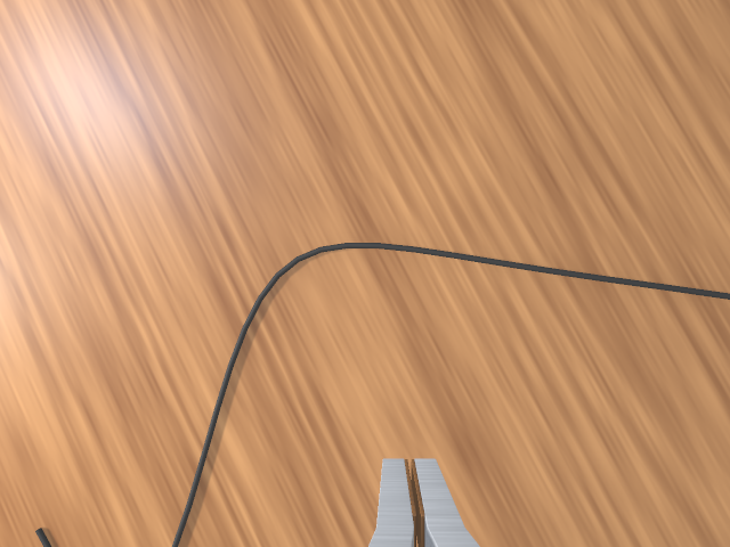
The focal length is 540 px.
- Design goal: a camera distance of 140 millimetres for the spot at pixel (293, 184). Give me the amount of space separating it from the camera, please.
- roughly 289 millimetres
